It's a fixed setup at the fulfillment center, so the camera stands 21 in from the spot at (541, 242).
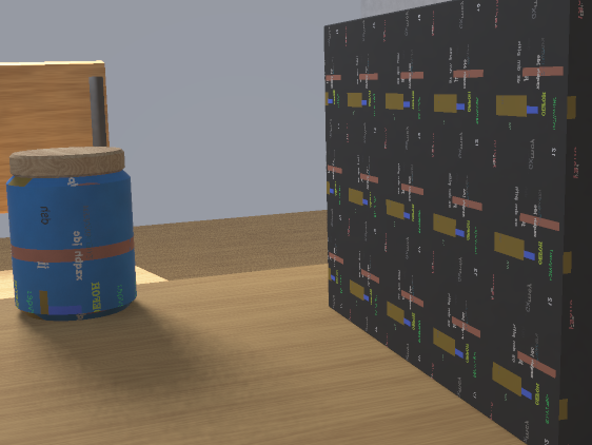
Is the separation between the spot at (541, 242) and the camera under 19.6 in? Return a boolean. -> false
